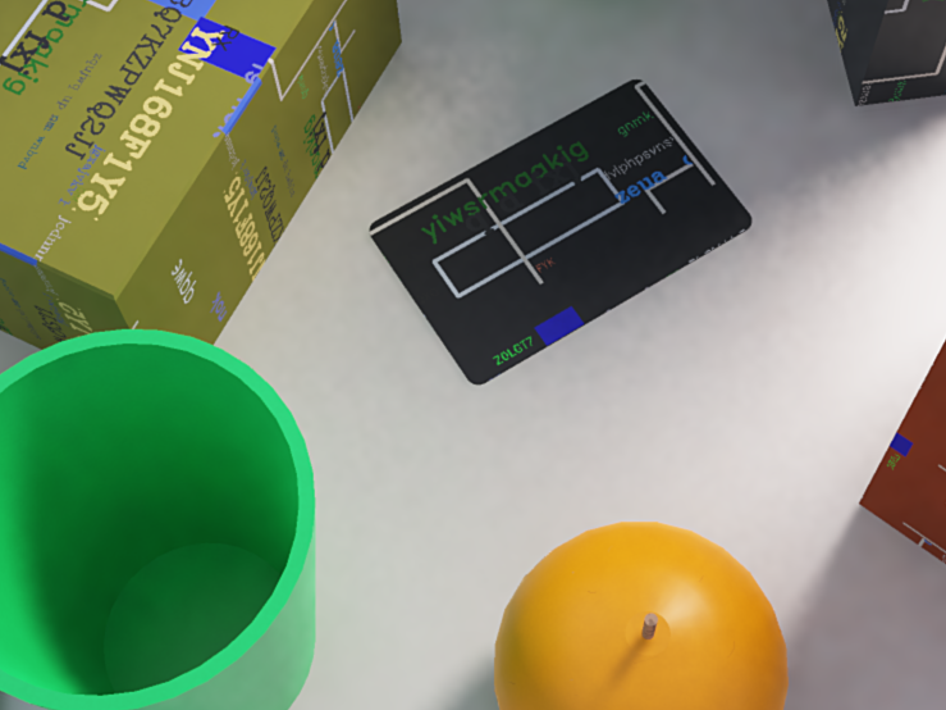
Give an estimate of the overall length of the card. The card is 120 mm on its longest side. 120 mm end to end.
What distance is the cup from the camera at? It's 528 mm away.
